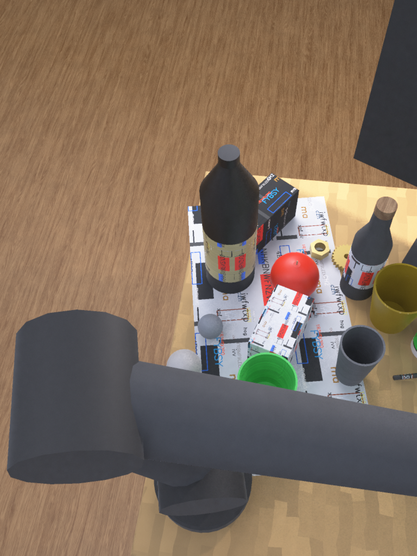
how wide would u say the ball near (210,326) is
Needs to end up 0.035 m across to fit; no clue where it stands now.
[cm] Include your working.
Distance ≈ 93.2 cm
Endpoints: (197, 326), (222, 326)
Size in the image = 222 − 197 = 25 px
Focal length ≈ 560 px
Actual size = distance × size in the image / focal length = 93.2 × 25 / 560 = 4.2 cm
